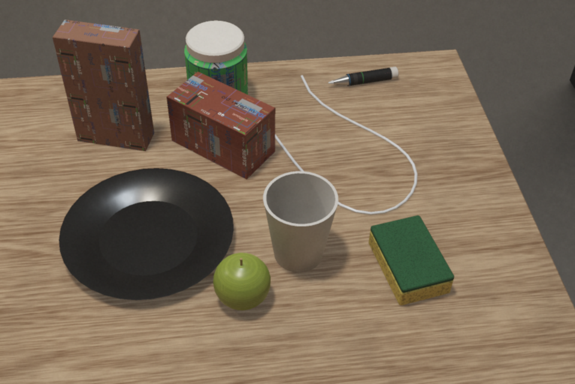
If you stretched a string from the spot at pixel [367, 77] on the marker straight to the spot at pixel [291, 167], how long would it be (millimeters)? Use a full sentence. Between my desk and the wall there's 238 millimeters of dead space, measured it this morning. Going straight from the spot at pixel [367, 77] on the marker to the spot at pixel [291, 167] covers 198 millimeters.
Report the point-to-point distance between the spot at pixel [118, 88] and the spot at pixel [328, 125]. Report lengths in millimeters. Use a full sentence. Going straight from the spot at pixel [118, 88] to the spot at pixel [328, 125] covers 282 millimeters.
